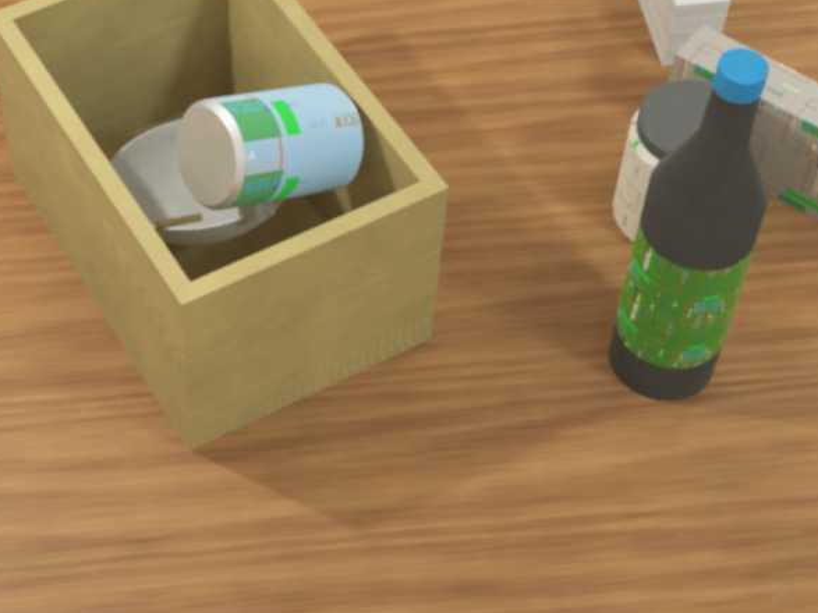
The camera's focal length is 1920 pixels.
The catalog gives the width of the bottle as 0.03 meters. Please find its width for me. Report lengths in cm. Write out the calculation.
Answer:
Actual size ≈ 3.0 cm (as stated)
No estimate is needed, so the answer is 3.0 cm.
